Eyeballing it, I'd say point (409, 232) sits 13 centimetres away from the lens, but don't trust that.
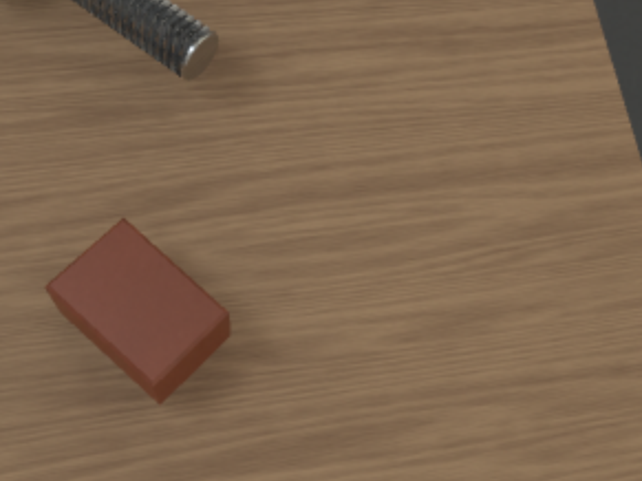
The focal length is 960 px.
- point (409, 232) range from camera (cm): 34
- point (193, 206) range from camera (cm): 34
